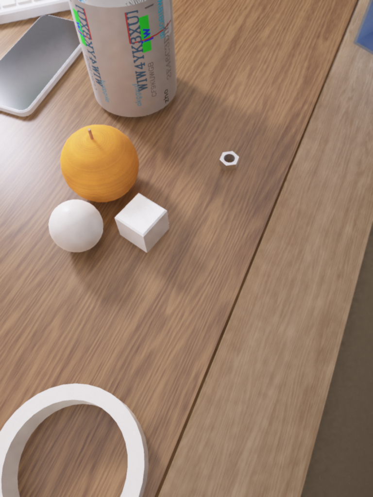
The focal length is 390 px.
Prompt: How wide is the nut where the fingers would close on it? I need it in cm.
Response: 1.7

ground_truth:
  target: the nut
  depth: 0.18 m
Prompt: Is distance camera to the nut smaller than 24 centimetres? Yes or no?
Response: yes

